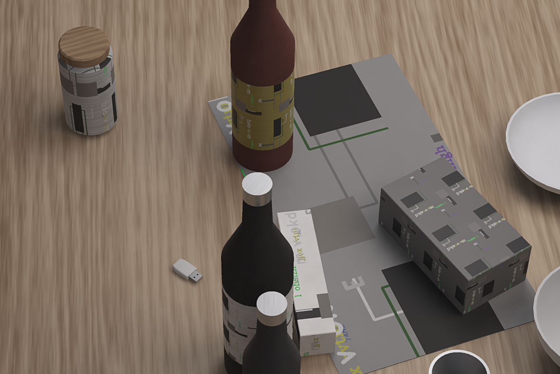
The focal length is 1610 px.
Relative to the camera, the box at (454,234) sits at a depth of 1.85 m.
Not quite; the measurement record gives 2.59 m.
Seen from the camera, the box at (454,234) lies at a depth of 2.59 m.
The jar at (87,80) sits 2.74 m from the camera.
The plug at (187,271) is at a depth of 2.64 m.
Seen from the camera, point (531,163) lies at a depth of 2.8 m.
